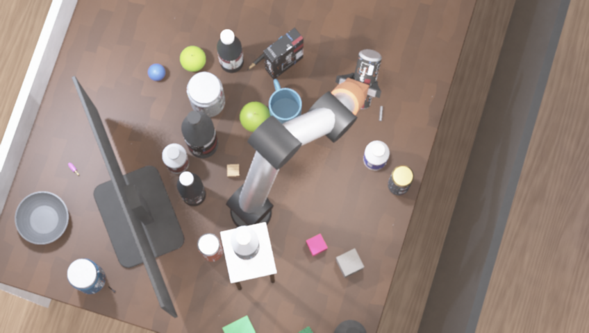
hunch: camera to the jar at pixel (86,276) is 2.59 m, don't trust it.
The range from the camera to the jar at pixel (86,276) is 3.06 m.
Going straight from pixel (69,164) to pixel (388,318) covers 1.31 m.
